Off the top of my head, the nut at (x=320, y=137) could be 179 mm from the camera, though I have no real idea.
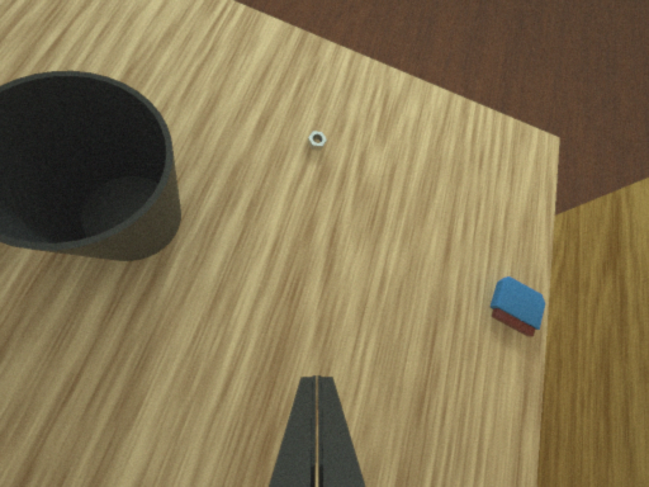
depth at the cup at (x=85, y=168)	199 mm
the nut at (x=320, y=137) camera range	260 mm
